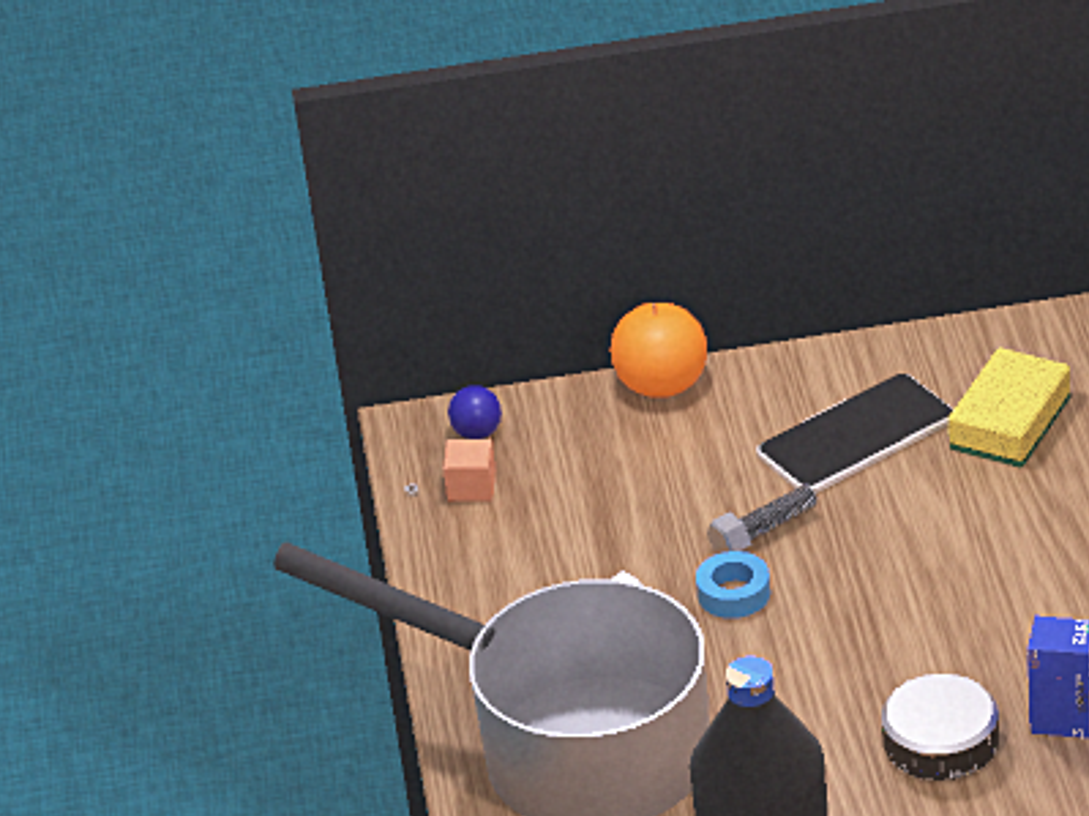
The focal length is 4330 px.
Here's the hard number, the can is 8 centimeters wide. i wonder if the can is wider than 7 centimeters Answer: yes
